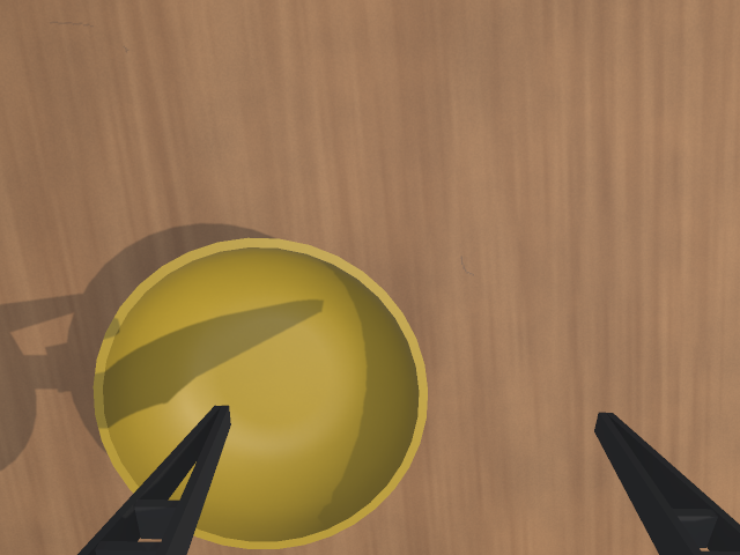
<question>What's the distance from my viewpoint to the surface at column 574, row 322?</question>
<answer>0.212 meters</answer>
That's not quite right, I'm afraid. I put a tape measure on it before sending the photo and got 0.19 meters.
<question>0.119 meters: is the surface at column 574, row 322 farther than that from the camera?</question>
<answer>yes</answer>
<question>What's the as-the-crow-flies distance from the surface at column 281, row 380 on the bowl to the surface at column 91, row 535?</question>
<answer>0.092 meters</answer>
